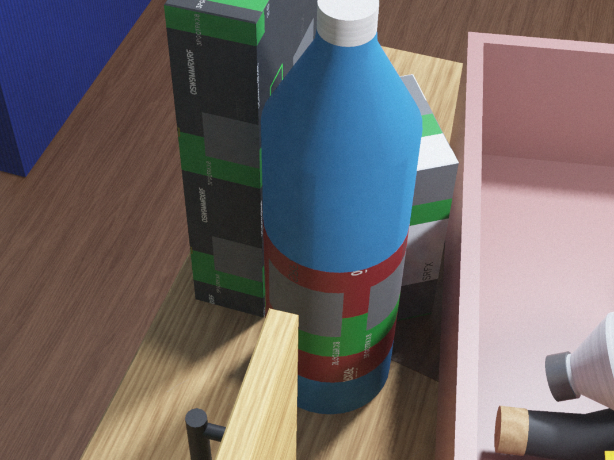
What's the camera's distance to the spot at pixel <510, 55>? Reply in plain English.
That's 79.3 centimetres.
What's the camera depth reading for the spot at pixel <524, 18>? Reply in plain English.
Estimated at 218.7 centimetres.
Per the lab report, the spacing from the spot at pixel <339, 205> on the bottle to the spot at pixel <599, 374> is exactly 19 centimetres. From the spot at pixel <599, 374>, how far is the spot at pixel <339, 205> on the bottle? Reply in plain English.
Straight line: 19 centimetres.
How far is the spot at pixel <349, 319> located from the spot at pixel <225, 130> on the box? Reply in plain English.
I get 13.1 centimetres.
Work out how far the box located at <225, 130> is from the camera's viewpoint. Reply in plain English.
Depth: 60 centimetres.
